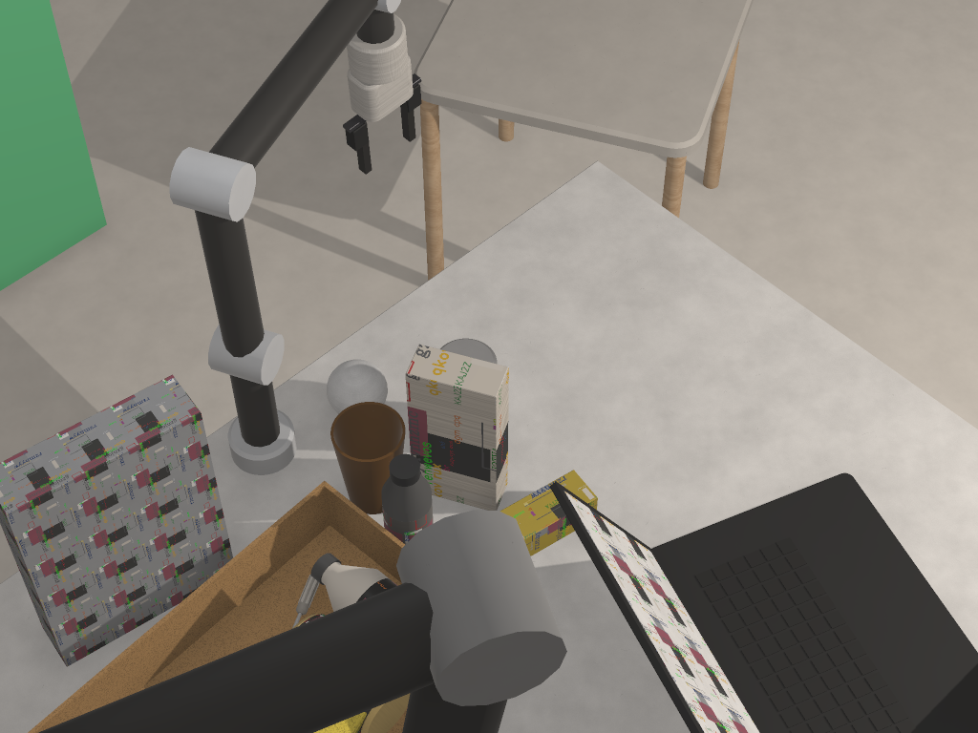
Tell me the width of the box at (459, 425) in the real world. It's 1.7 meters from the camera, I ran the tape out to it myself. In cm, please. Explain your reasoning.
Depth = 170.0 cm (from the question)
Opposite edges: (409, 427), (507, 428)
Apparent span = sqrt((507 - 409)^2 + (428 - 427)^2) = 98 px
Focal length ≈ 1720 px
Real span = depth * apparent span / focal length = 170.0 * 98 / 1720 = 9.7 cm
